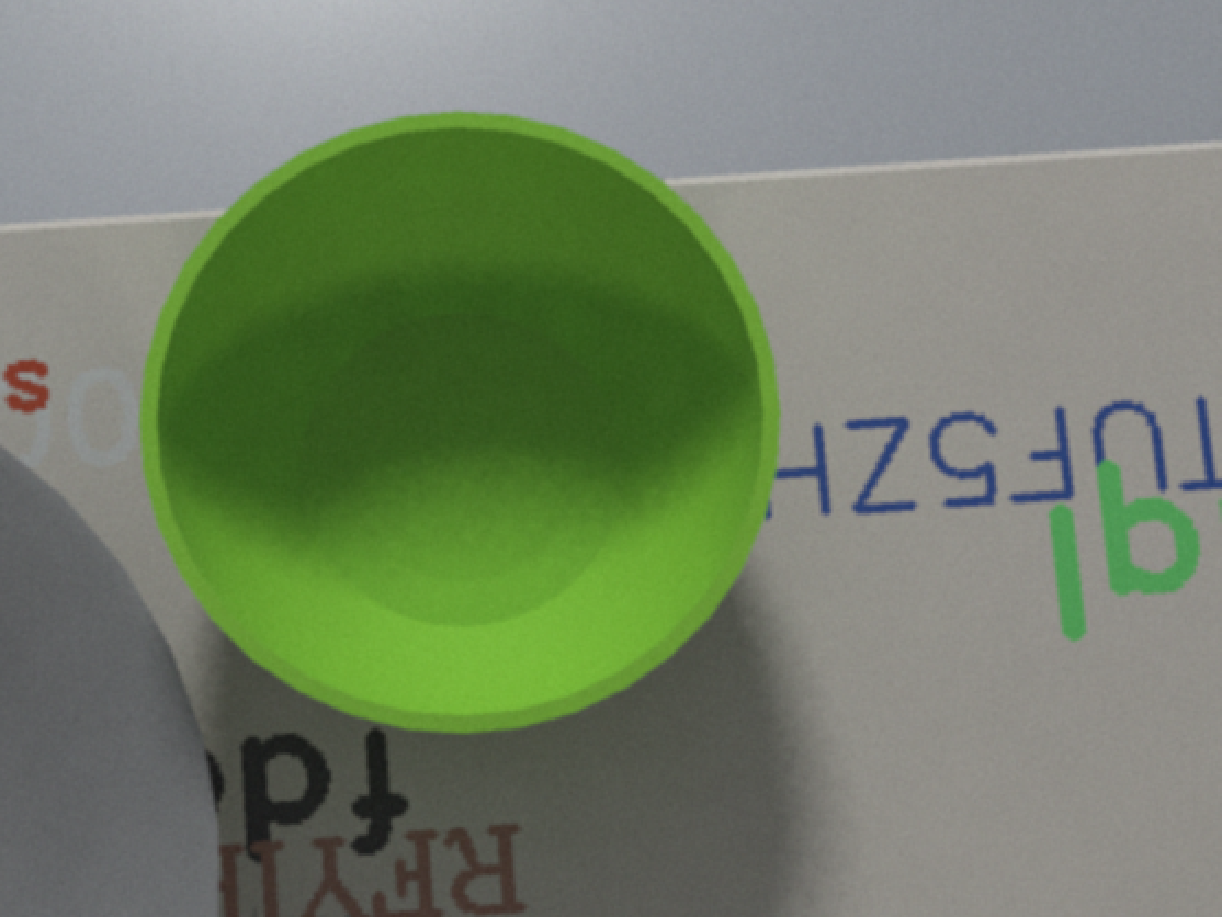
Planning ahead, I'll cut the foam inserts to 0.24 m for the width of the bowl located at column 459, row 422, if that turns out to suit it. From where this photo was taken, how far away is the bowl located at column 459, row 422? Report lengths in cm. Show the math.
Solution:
Real size ≈ 11.0 cm
Edges: (237, 643), (681, 199)
Size in the image = √((681 - 237)² + (643 - 199)²) = 628 px
Focal length ≈ 3600 px
Depth = focal length × real size / size in the image = 3600 × 11.0 / 628 = 63.1 cm
